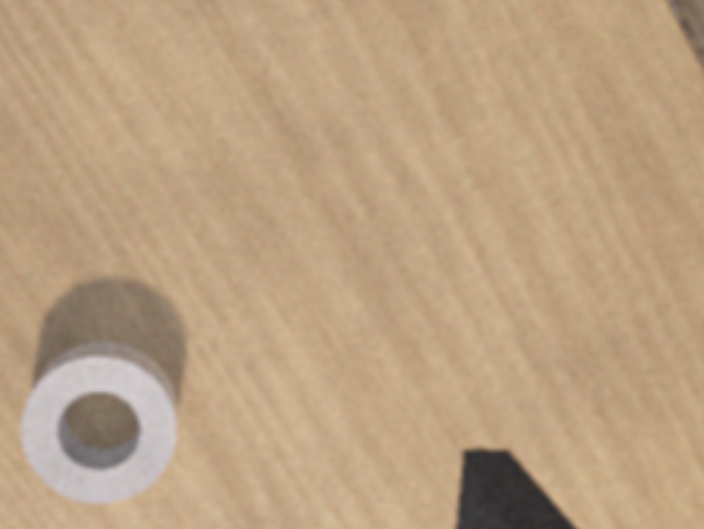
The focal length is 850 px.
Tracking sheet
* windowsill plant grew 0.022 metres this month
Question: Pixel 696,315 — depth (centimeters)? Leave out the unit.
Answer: 37.4

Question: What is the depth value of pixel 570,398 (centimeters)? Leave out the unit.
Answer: 37.2

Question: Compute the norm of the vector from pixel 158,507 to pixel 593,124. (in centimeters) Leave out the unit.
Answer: 23.4

